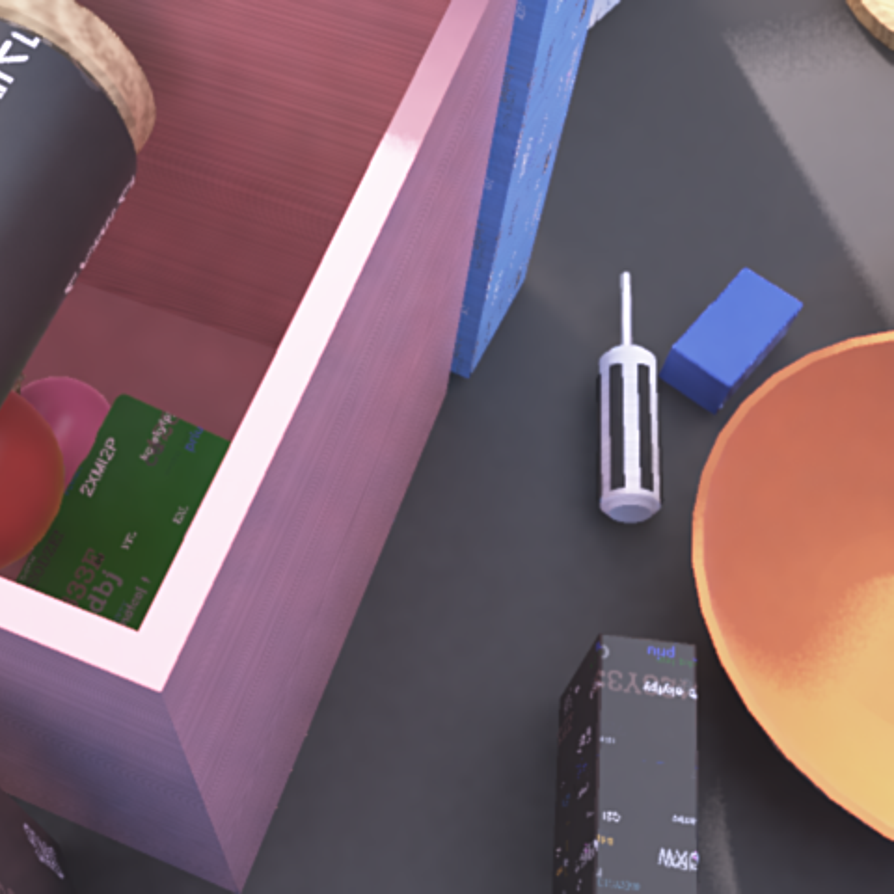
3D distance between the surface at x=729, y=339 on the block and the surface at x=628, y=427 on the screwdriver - 5.7 cm
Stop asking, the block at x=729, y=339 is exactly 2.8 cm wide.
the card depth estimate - 41.4 cm
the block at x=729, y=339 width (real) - 2.8 cm
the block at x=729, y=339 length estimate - 5.5 cm
